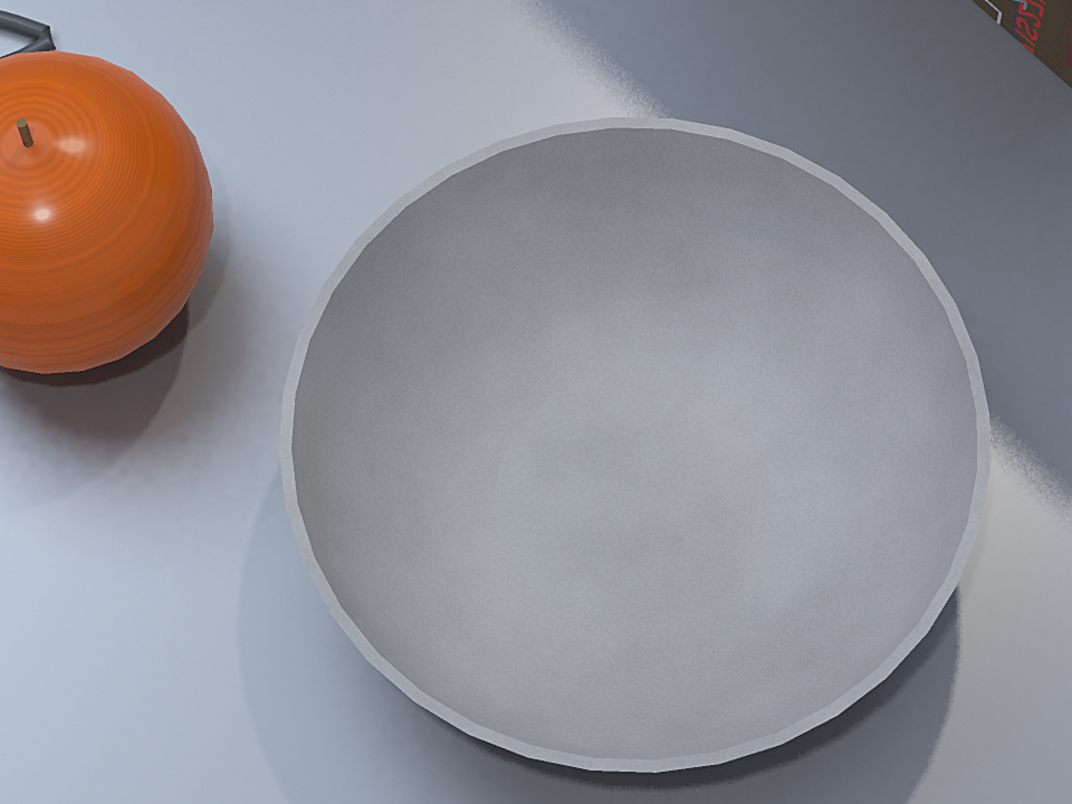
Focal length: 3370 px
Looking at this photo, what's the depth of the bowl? About 33.4 inches.
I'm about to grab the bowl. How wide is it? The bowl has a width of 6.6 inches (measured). 6.6 inches.
